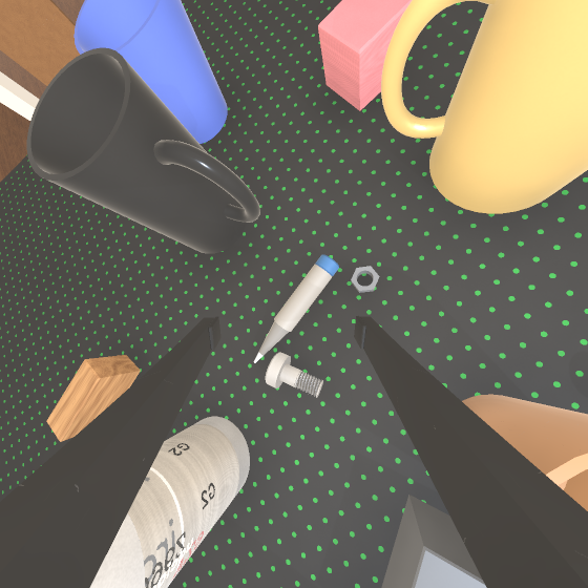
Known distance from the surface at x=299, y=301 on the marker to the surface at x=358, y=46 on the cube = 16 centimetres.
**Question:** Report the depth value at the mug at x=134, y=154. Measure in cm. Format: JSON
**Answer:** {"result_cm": 10}

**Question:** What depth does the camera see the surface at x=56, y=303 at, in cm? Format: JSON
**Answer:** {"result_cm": 24}

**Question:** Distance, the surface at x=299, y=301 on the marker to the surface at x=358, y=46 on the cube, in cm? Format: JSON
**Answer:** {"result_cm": 16}

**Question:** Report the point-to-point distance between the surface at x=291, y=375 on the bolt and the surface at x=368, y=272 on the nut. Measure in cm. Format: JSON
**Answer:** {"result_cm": 8}

